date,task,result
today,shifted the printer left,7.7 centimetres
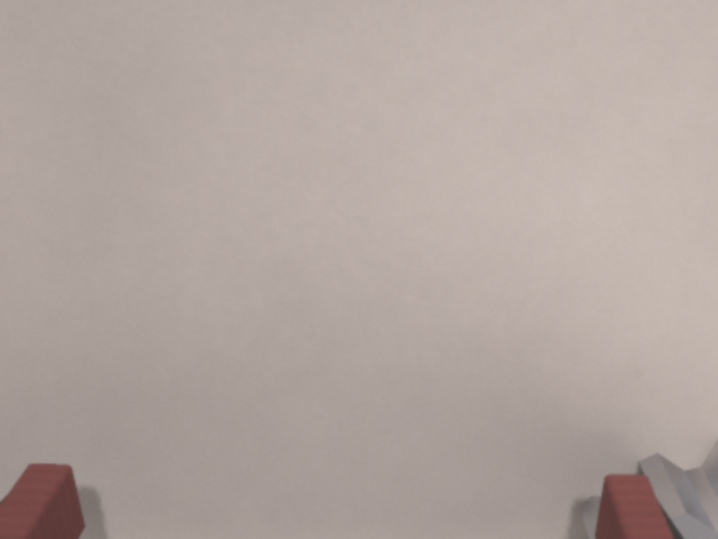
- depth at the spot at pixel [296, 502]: 12.5 centimetres.
